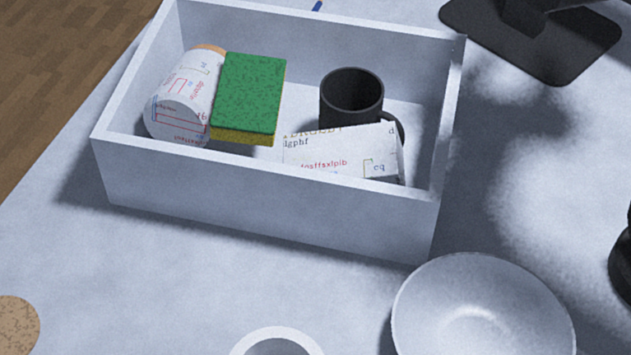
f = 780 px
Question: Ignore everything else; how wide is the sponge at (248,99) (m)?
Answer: 0.073 m.

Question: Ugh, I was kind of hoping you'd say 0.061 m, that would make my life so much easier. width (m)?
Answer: 0.073 m.

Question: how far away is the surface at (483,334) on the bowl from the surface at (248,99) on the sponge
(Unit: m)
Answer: 0.362 m.

